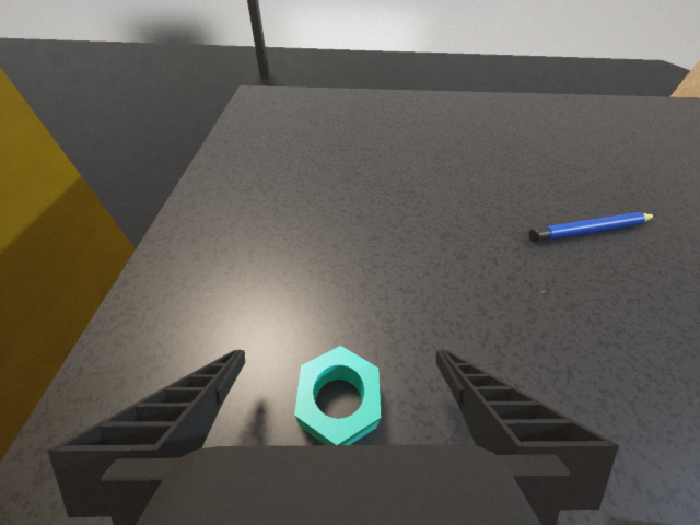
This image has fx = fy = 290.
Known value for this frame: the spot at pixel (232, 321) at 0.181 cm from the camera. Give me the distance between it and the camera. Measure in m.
About 0.181 meters, going by the photo. Is 0.181 cm a typo?
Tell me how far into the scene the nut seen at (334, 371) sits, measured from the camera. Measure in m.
0.15 meters
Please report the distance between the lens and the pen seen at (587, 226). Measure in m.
0.24 meters
